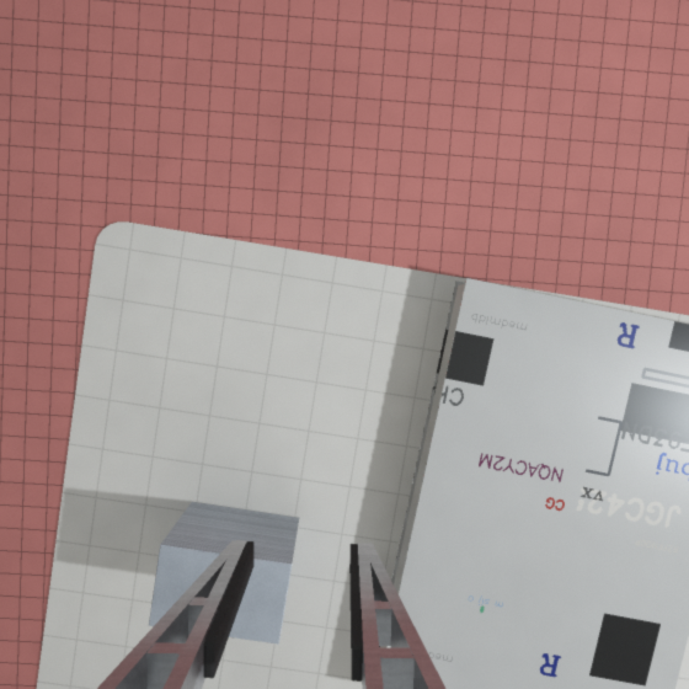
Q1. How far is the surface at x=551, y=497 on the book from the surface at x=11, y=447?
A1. Around 27.1 cm

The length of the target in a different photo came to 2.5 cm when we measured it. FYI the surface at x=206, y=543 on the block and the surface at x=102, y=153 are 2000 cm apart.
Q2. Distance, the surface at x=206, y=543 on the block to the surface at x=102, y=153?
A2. It looks closer to 19.3 cm, so I'd double-check that 2000 cm.

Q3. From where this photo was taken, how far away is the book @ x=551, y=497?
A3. Around 25 cm

